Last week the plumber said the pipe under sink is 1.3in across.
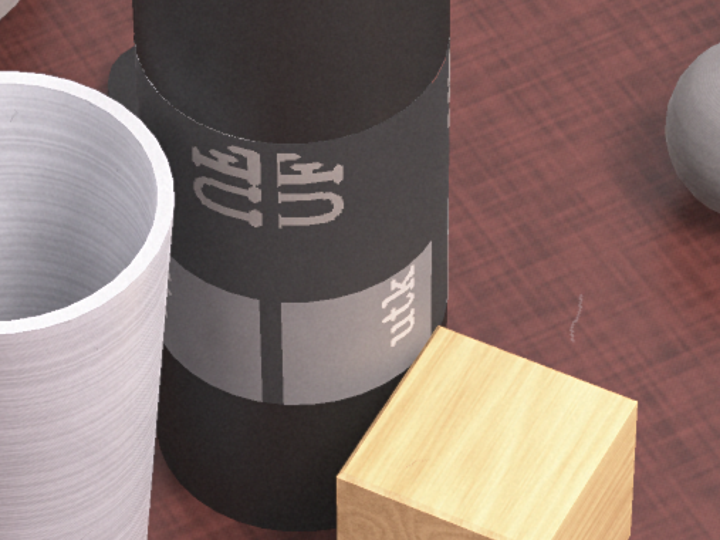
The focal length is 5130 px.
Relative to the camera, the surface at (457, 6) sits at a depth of 44.8in.
